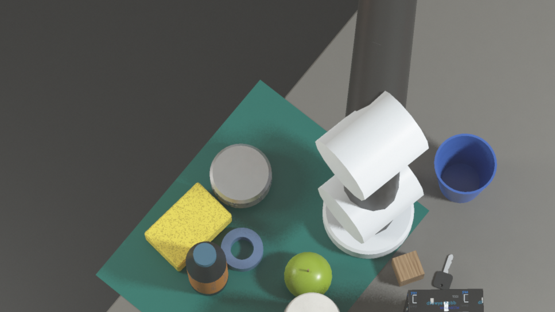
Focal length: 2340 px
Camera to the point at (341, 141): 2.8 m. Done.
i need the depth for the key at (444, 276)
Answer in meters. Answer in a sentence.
The camera is 3.15 m from the key at (444, 276).
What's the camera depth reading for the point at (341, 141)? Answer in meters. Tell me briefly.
From what you told me, 2.8 m.
